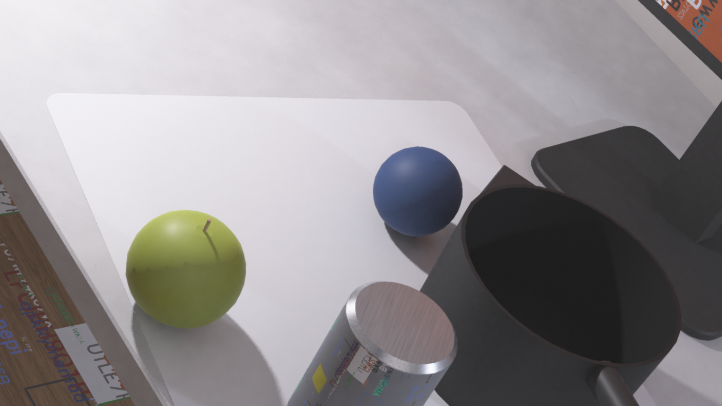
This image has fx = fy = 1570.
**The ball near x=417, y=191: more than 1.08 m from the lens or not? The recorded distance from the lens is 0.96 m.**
no

